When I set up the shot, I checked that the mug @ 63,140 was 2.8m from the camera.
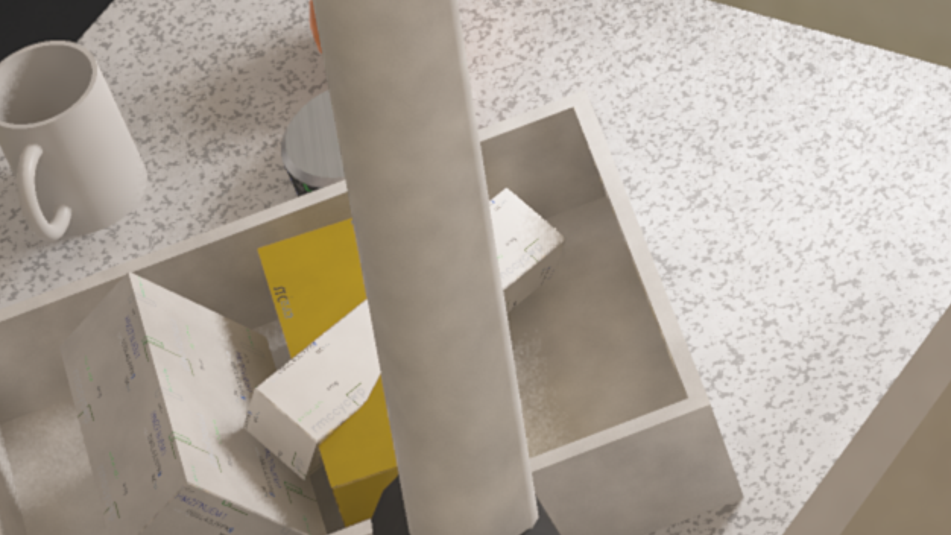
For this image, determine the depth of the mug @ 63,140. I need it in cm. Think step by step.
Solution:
Distance = 280.0 cm (your figure)
No estimate is needed, so the answer is 280.0 cm.
